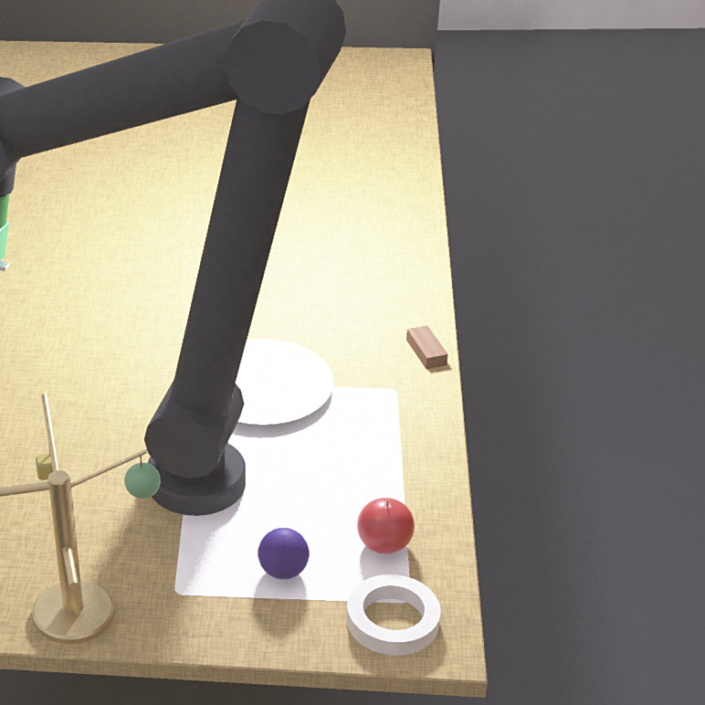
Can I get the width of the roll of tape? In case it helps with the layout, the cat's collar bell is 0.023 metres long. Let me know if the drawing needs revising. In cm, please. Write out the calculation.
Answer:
Depth ≈ 172.5 cm
Opposite edges: (347, 609), (438, 620)
Span in pixels = √((438 - 347)² + (620 - 609)²) = 92 px
Focal length ≈ 1400 px
True span = depth × span in pixels / focal length = 172.5 × 92 / 1400 = 11.3 cm
